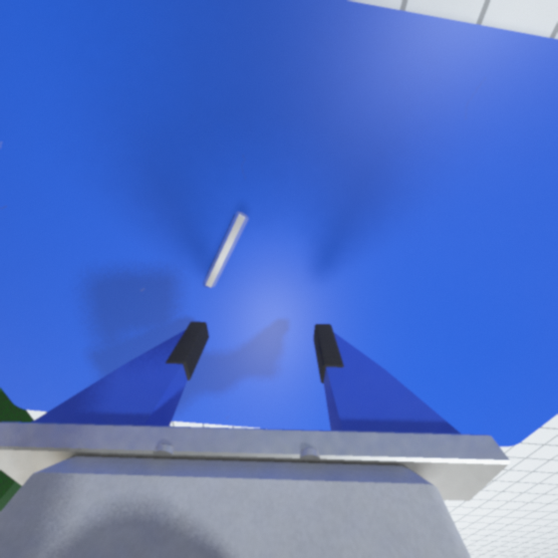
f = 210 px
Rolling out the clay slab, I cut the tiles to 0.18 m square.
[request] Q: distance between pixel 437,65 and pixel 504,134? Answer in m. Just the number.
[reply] 0.04
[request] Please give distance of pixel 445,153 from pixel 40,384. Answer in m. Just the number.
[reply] 0.298
